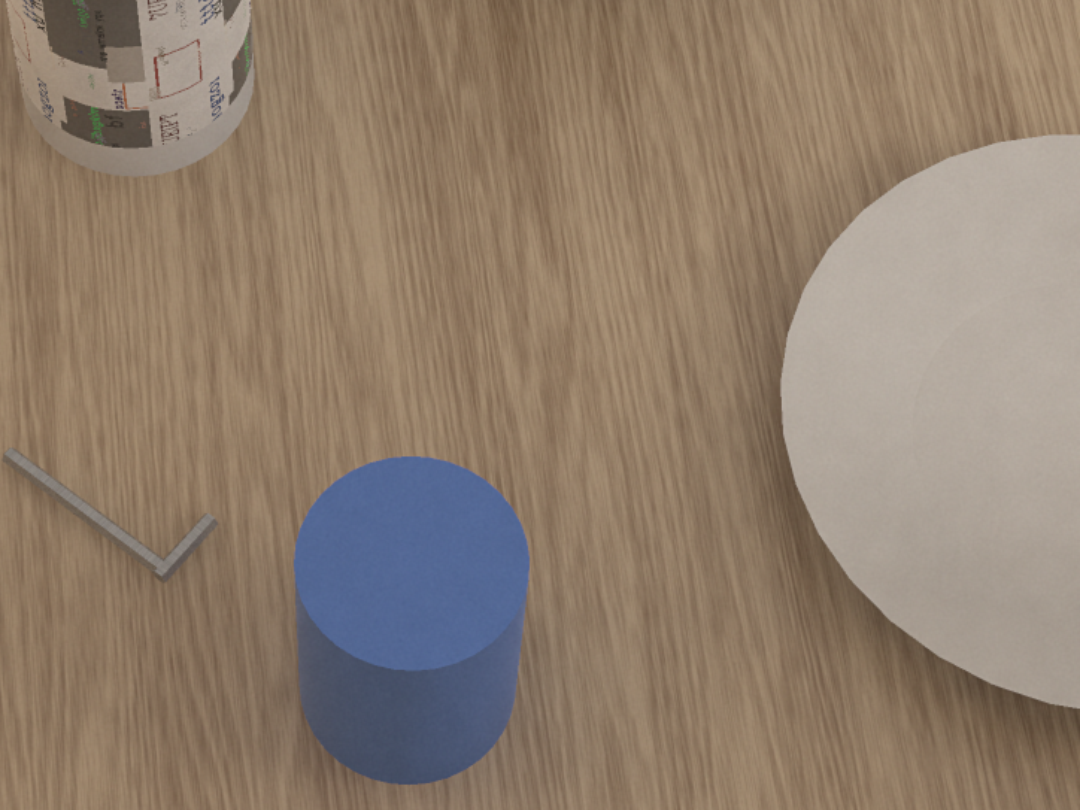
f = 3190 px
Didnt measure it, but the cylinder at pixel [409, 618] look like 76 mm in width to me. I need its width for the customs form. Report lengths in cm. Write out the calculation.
Distance from the camera ≈ 76.3 cm
Opposite edges: (297, 620), (522, 620)
Apparent size = 522 − 297 = 225 px
True size = distance from the camera × apparent size ÷ focal length = 76.3 × 225 ÷ 3190 = 5.4 cm
